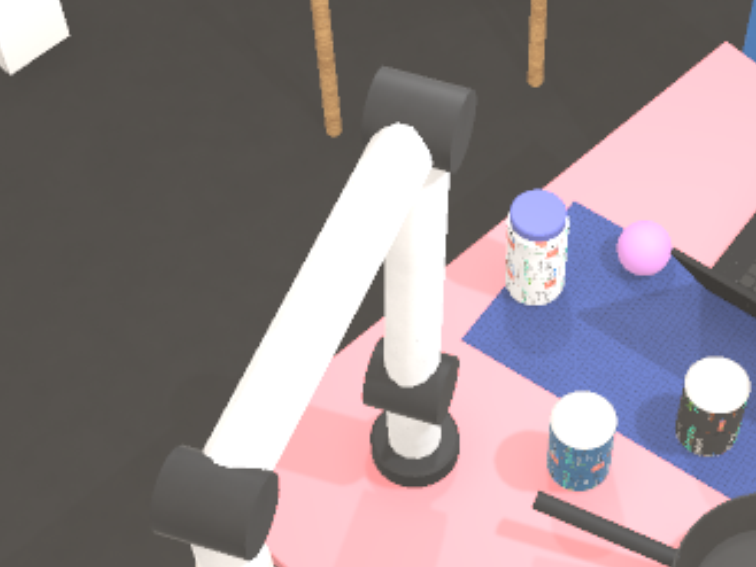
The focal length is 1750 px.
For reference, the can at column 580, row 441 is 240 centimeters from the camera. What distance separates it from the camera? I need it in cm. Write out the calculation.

Distance ≈ 240.0 cm (given)
There's nothing to calculate: the depth is 240.0 cm.
